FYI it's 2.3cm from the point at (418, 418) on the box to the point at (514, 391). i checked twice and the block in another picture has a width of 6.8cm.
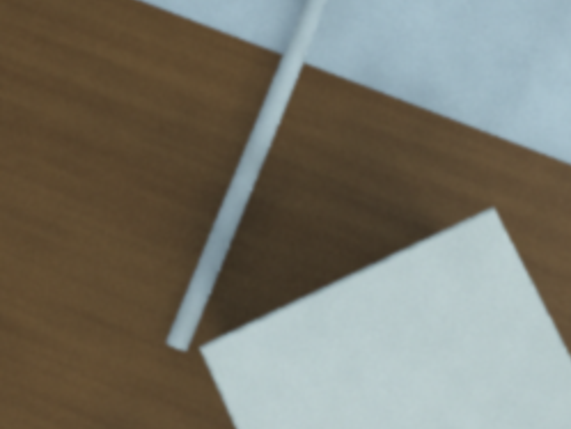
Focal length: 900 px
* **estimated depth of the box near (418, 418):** 20.9cm.
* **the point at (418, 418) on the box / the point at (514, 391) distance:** 2.3cm.
